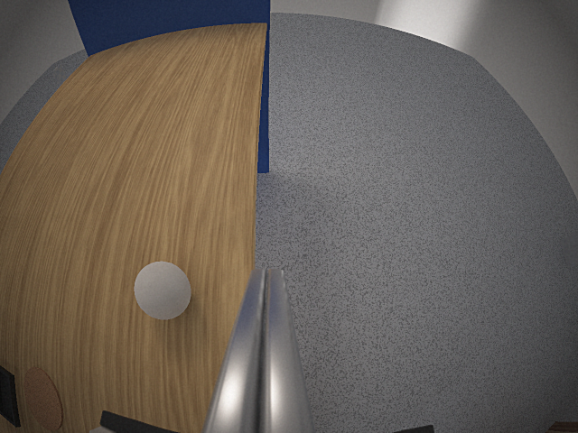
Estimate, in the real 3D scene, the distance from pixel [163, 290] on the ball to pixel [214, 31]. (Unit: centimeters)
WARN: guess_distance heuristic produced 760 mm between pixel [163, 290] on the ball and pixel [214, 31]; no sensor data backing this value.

75.6 cm

